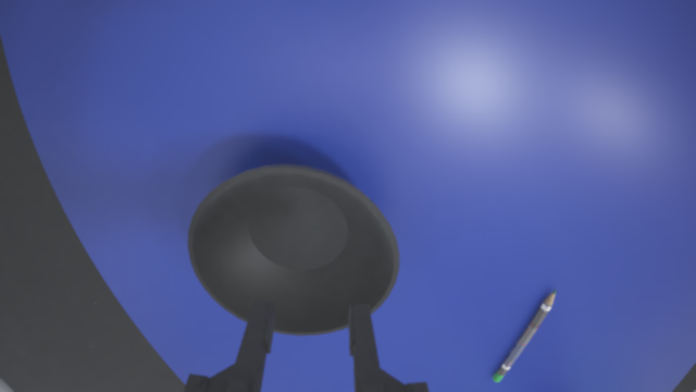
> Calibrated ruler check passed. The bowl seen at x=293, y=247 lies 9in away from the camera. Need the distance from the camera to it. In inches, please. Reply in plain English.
That's 9in.
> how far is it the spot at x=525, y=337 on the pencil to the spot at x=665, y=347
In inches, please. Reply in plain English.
Straight line: 14in.
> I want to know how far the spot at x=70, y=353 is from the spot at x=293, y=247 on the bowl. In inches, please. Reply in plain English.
It comes to 101in.
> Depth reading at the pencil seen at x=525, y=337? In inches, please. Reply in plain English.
Depth: 11in.
